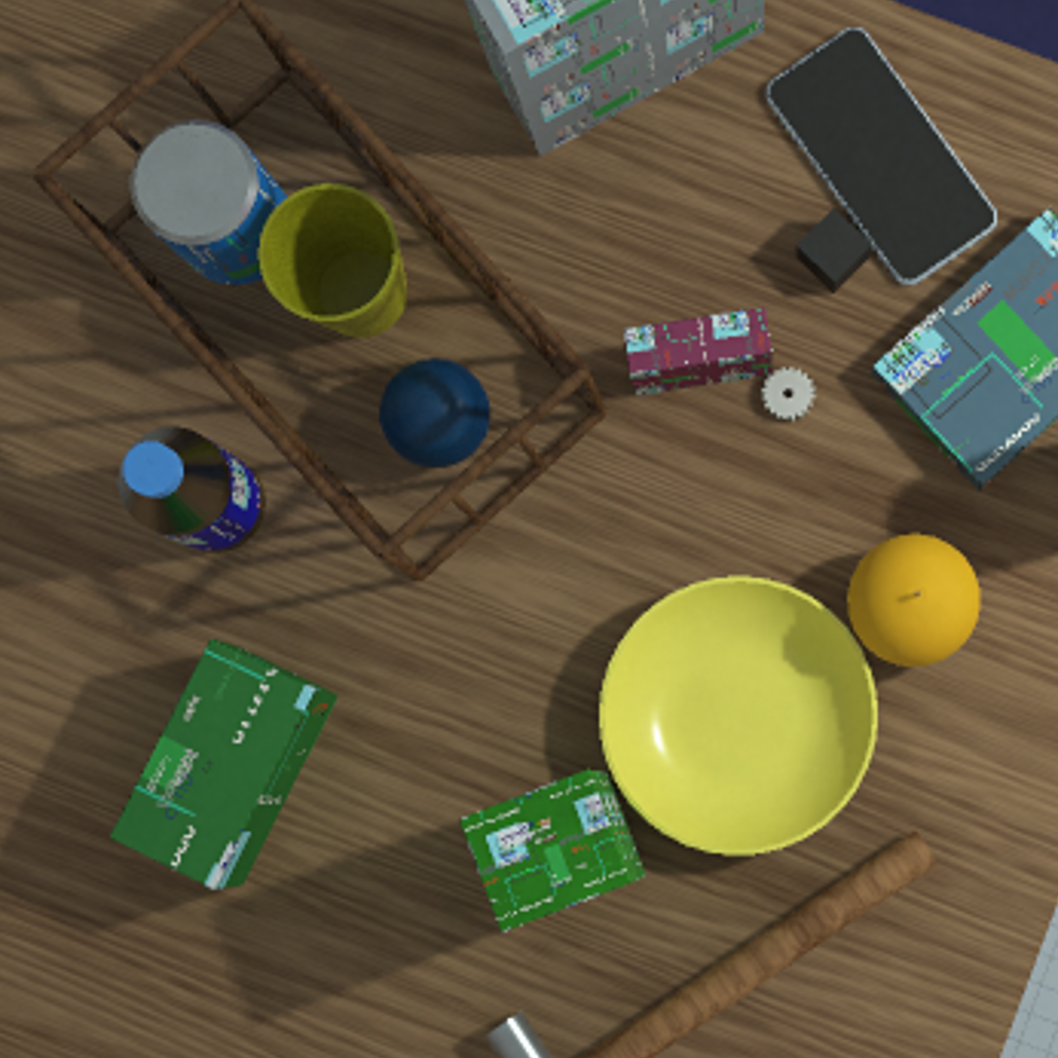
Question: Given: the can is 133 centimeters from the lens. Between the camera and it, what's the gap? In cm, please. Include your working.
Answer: Distance ≈ 133.0 cm (your figure)
No estimate is needed, so the answer is 133.0 cm.
